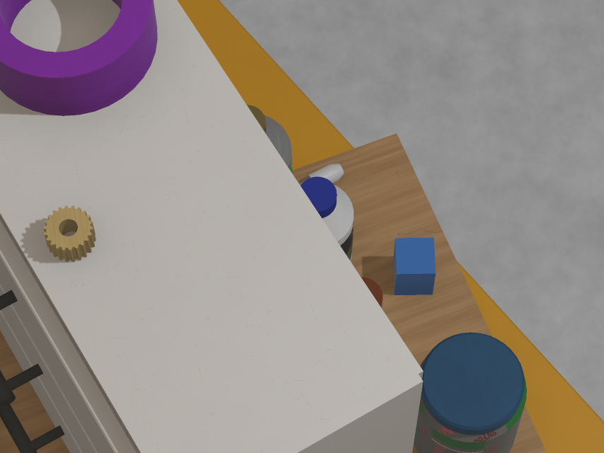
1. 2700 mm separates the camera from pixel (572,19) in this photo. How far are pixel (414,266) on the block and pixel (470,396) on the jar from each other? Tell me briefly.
Straight line: 154 mm.
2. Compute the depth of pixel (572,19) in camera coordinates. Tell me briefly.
From what you told me, 2700 mm.
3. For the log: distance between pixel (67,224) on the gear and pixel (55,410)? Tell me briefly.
300 mm
